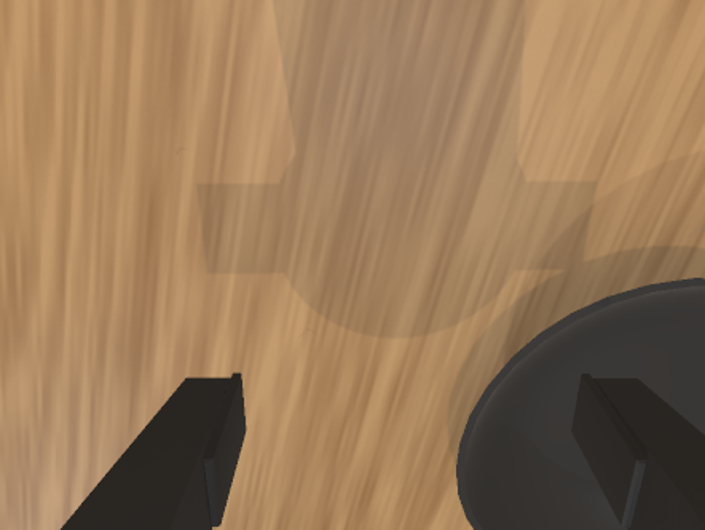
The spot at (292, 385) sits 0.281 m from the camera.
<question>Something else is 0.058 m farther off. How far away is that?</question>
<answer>0.339 m</answer>
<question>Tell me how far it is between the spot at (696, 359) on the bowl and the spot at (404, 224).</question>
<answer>0.163 m</answer>
